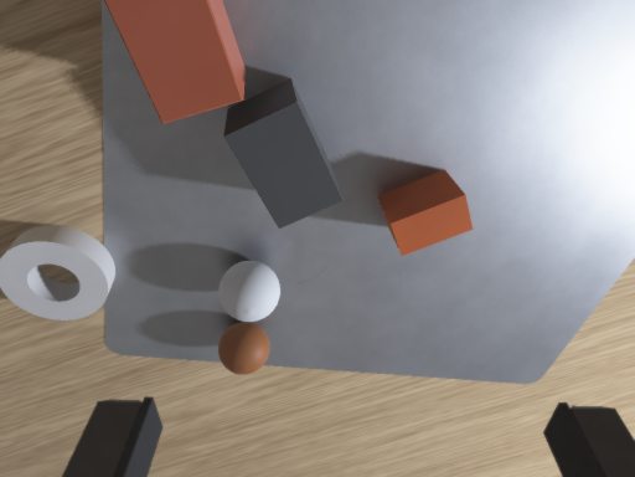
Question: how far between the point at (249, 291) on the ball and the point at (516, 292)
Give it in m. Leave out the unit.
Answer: 0.23

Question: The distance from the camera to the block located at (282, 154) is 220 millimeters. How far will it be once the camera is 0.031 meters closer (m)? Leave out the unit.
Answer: 0.189

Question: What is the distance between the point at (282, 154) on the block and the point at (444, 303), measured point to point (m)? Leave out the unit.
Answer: 0.199

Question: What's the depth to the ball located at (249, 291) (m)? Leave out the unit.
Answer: 0.274

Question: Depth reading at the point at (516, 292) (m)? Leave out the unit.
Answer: 0.353

